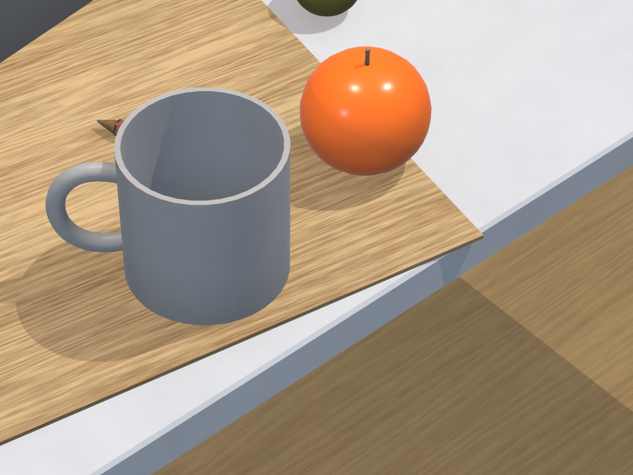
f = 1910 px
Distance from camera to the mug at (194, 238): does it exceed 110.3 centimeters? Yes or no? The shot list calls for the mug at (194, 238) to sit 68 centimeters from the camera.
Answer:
no
